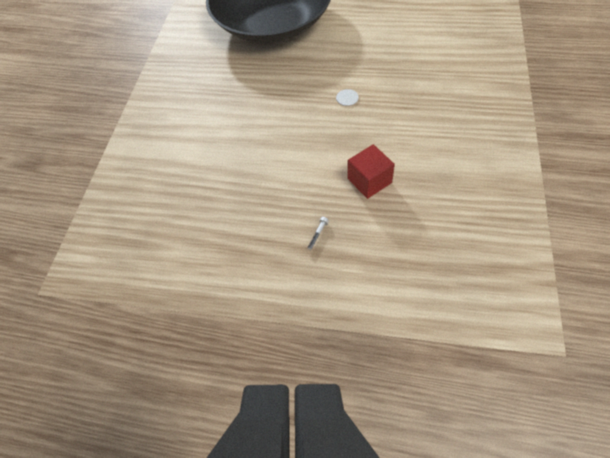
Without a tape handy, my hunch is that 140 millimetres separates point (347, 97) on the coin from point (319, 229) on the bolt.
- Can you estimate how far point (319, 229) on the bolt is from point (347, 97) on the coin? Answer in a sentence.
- As the crow flies, point (347, 97) on the coin to point (319, 229) on the bolt is 154 millimetres.
